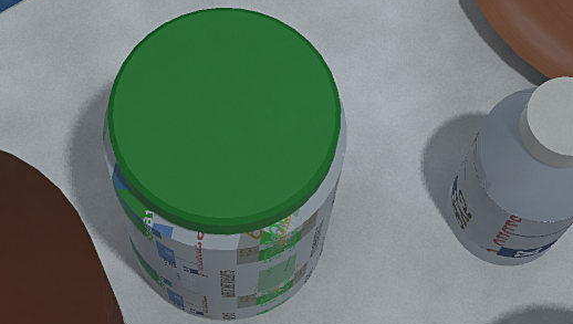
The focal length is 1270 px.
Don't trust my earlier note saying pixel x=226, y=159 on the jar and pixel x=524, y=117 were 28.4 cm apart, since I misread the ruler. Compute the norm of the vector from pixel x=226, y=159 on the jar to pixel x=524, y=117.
The distance is about 11.4 cm.
